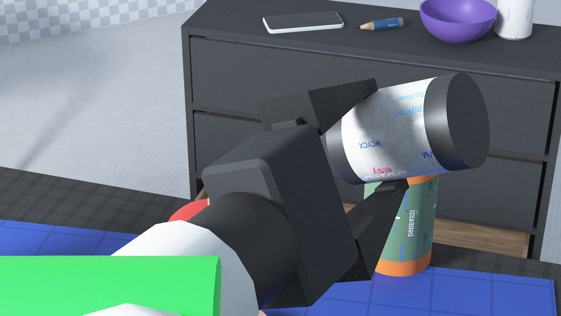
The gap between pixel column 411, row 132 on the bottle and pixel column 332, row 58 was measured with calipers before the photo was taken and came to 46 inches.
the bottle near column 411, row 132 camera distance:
22.5 inches
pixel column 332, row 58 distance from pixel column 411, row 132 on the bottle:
46 inches
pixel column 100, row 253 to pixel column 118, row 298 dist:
18.6 inches
